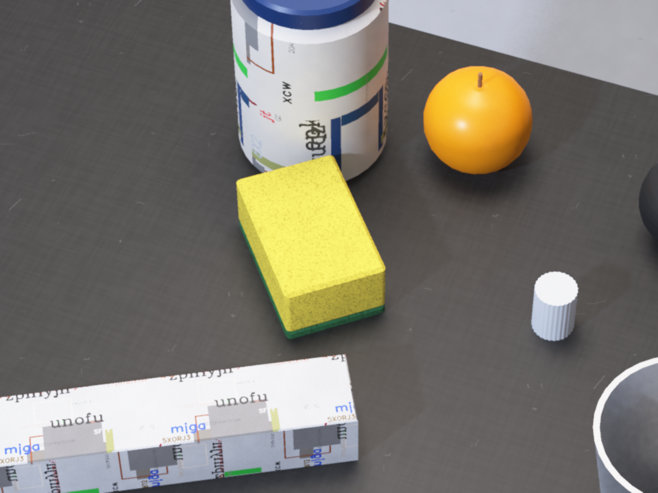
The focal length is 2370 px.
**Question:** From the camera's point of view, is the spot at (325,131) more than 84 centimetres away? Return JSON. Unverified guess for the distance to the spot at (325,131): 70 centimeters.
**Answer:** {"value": true}

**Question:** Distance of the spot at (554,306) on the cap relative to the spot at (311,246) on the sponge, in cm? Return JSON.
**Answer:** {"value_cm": 14}

